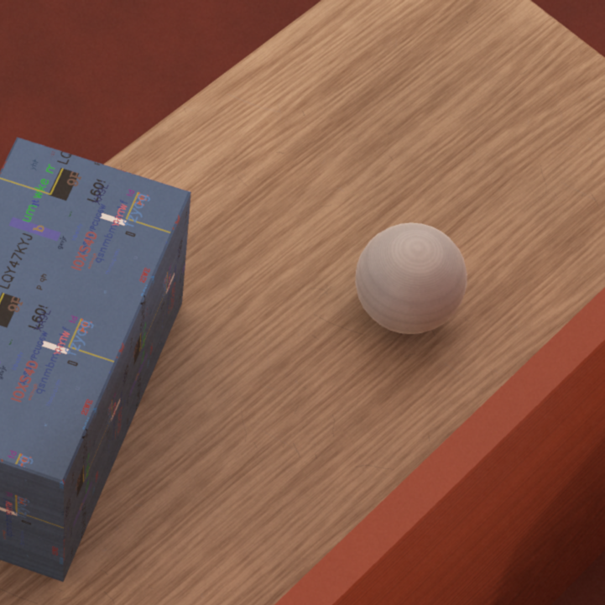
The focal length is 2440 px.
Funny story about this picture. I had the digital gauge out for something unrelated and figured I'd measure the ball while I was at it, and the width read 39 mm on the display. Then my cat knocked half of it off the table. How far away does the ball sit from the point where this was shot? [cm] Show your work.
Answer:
True size = 3.9 cm (as stated)
Edge pixels: (372, 239), (450, 317)
Size in the image = √((450 - 372)² + (317 - 239)²) = 110 px
Distance from the camera = focal length · true size / size in the image = 2440 · 3.9 / 110 = 86.5 cm
